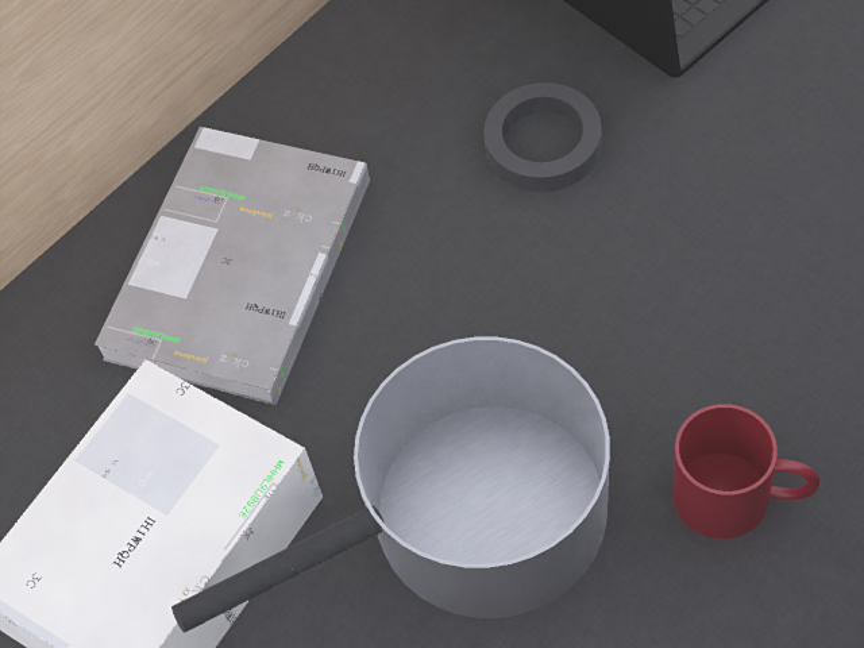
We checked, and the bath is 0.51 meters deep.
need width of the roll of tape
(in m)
0.11

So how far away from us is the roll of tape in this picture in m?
1.62

